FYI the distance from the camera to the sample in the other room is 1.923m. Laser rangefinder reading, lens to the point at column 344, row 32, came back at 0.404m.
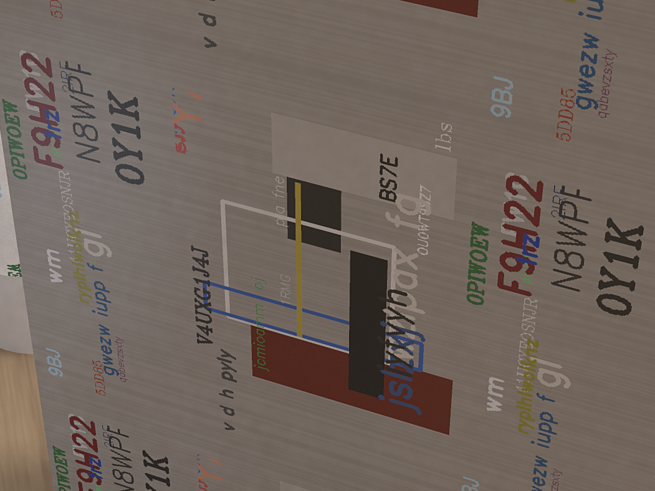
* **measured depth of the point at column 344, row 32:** 0.404m
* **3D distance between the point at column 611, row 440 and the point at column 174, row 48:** 0.154m
